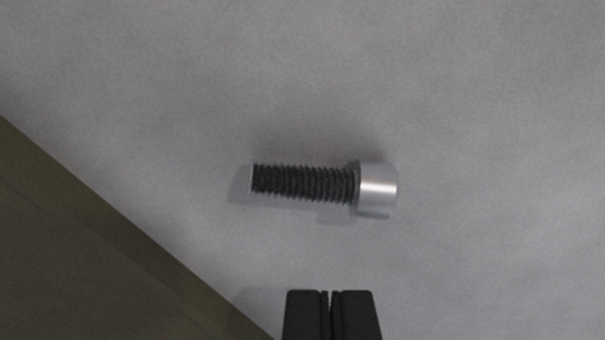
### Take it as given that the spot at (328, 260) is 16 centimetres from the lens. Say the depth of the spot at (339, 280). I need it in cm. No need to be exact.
17 centimetres.

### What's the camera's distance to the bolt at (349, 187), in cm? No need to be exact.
12 centimetres.

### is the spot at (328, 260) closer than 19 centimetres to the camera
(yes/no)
Yes.

